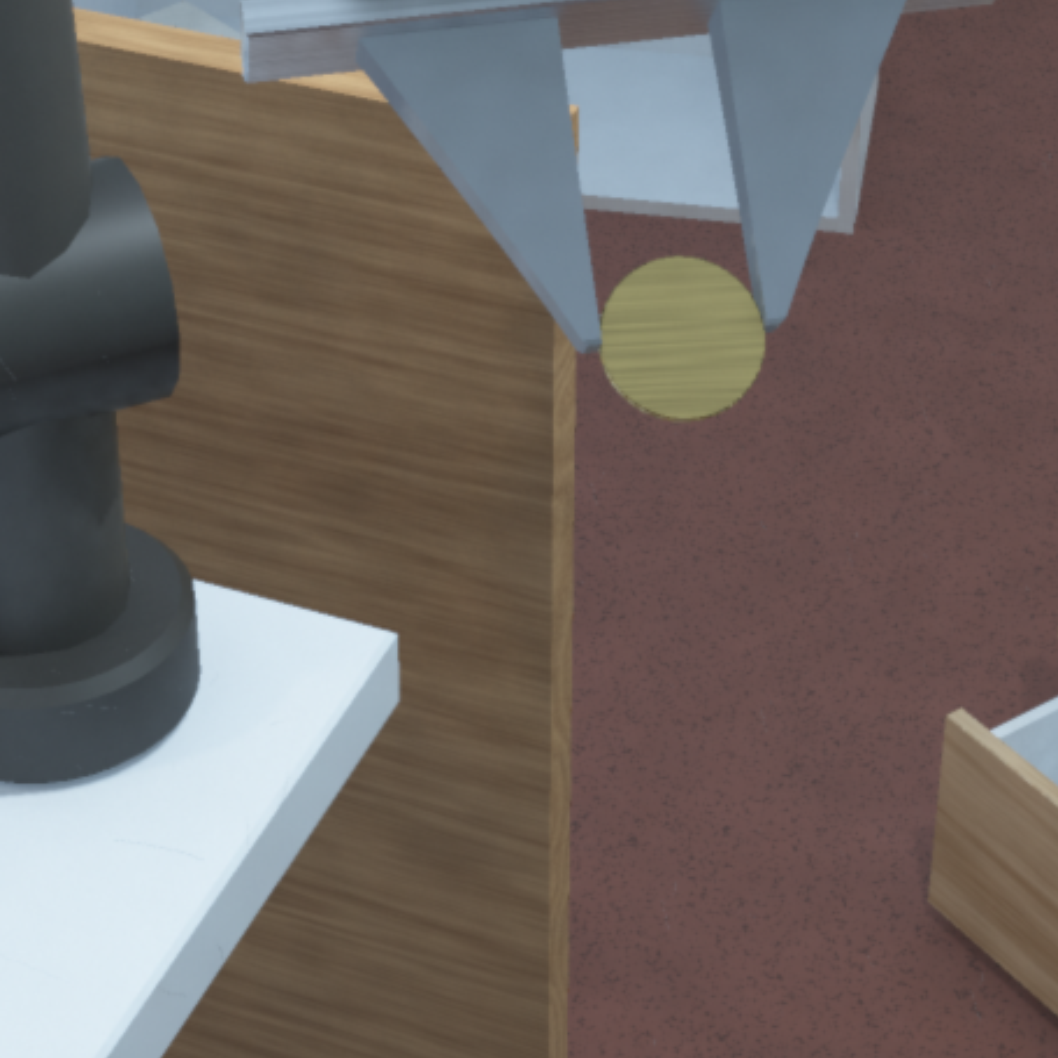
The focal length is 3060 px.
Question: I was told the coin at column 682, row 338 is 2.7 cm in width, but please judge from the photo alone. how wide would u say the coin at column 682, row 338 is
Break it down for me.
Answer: Depth ≈ 42.2 cm
Edge pixels: (603, 339), (763, 339)
Size in the image = 763 - 603 = 160 px
True size = depth · size in the image / focal length = 42.2 · 160 / 3060 = 2.2 cm
